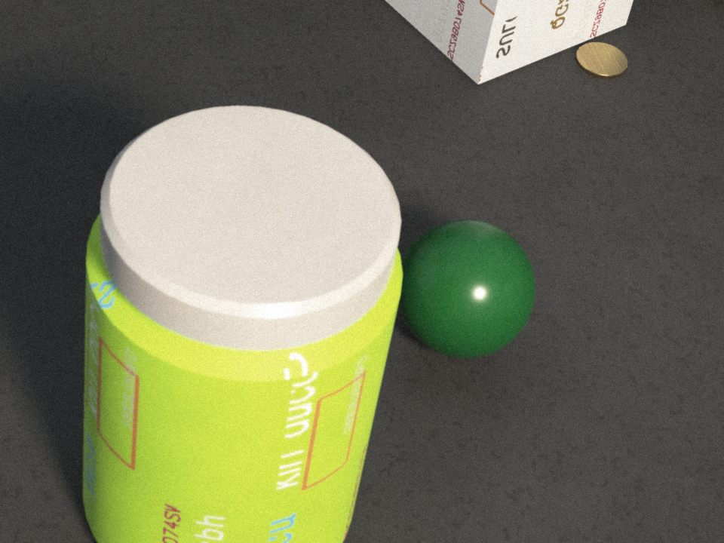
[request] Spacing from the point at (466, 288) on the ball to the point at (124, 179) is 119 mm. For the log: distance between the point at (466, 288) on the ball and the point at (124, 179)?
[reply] 119 mm.
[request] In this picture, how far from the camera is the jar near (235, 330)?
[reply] 308 mm.
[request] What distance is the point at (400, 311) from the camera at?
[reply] 431 mm.
